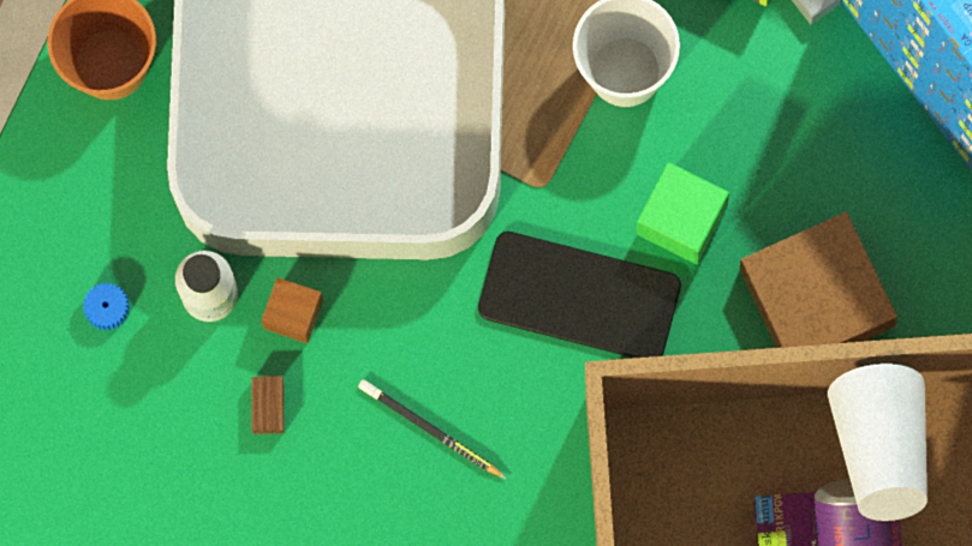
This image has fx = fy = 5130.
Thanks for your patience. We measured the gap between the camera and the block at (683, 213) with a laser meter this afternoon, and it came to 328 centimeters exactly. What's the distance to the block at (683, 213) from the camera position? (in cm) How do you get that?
Distance from the camera ≈ 328.0 cm, as given
There's nothing to calculate: the depth is 328.0 cm.
